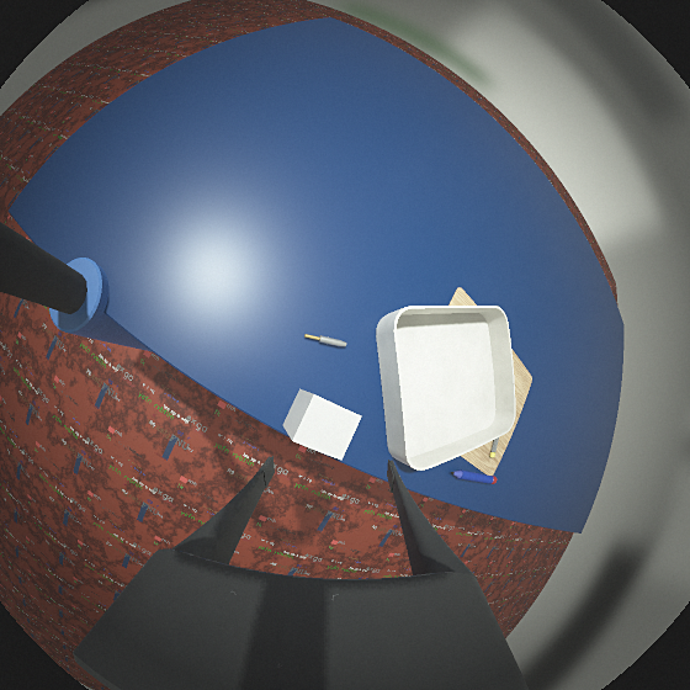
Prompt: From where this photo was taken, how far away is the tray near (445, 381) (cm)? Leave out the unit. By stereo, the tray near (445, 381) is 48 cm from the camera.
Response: 48

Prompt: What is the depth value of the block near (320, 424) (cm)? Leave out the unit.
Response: 30.4

